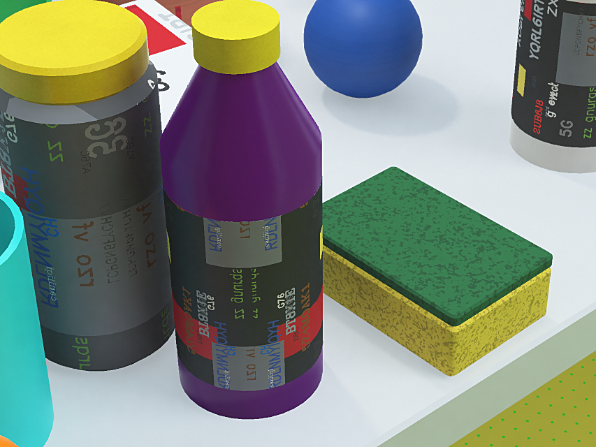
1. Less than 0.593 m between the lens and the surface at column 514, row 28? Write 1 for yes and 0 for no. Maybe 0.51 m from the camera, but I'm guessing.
0
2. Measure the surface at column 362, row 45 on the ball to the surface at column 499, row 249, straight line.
0.169 m
